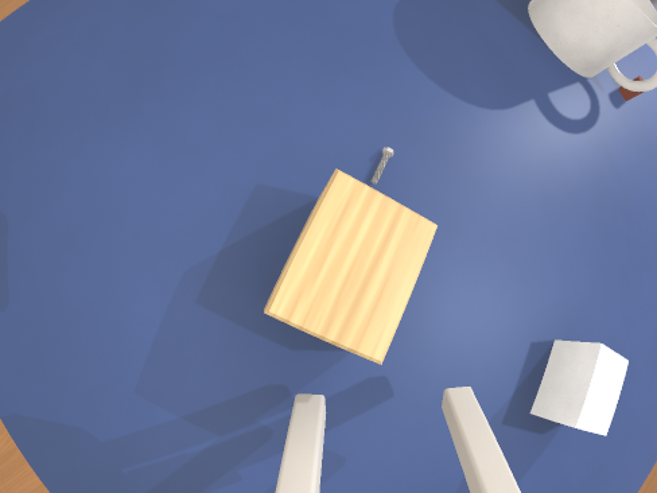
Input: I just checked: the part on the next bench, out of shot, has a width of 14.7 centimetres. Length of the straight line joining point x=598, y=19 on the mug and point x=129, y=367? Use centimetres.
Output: Approx. 35 cm
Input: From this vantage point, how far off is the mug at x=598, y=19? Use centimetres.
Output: Approx. 15.2 cm
